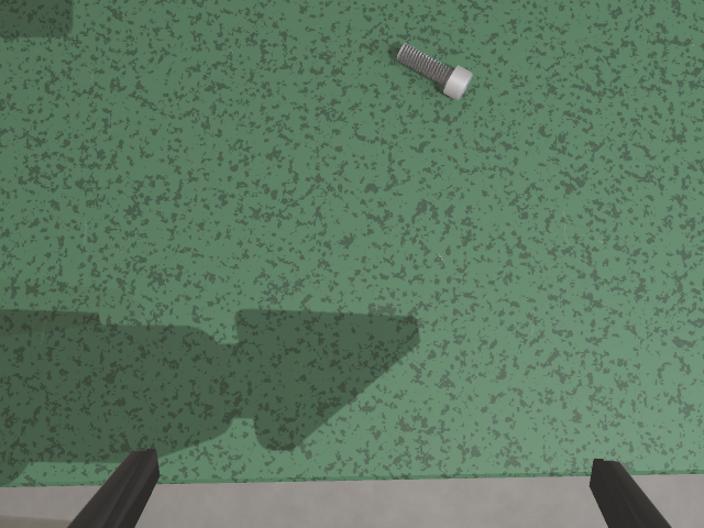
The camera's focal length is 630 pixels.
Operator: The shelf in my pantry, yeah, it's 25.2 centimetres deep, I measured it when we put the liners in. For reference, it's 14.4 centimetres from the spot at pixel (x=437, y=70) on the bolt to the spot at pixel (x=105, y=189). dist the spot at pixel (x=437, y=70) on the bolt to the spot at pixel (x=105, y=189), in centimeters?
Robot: 14.4 centimetres.
